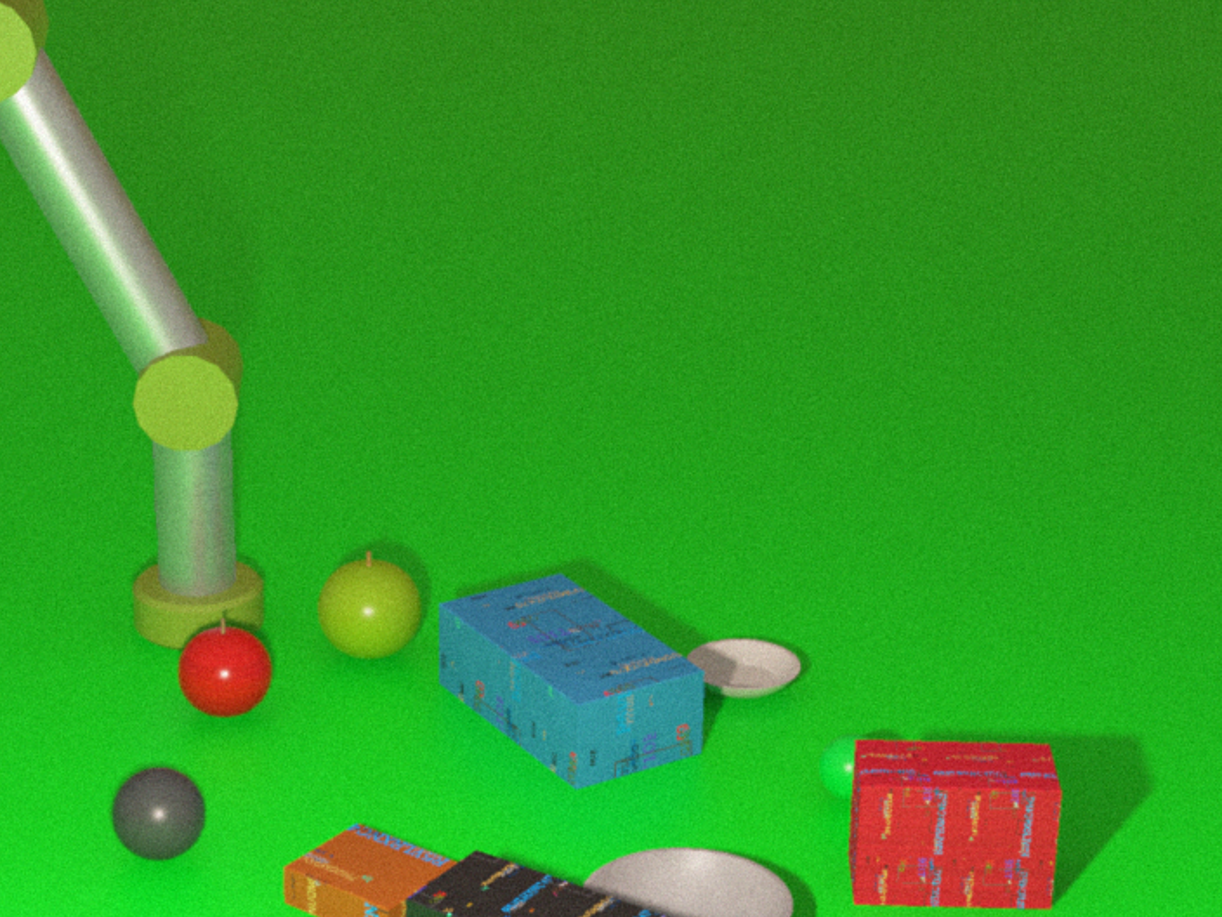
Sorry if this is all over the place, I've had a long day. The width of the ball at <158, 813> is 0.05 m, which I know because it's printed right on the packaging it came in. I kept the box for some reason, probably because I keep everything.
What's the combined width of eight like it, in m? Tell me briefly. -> Going by the figure you gave, it's 0.4 m.
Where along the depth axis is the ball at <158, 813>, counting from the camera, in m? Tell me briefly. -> The camera depth at the ball at <158, 813> is 1.66 m.
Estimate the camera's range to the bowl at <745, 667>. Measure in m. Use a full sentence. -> The bowl at <745, 667> has a depth from the camera of 1.92 m.
